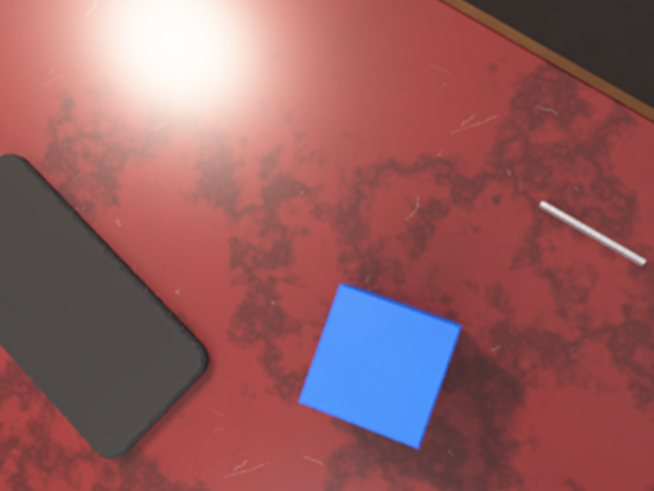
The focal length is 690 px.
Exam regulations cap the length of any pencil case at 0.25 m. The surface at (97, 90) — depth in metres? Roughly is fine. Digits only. 0.37
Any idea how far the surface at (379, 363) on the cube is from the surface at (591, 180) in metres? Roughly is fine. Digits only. 0.14
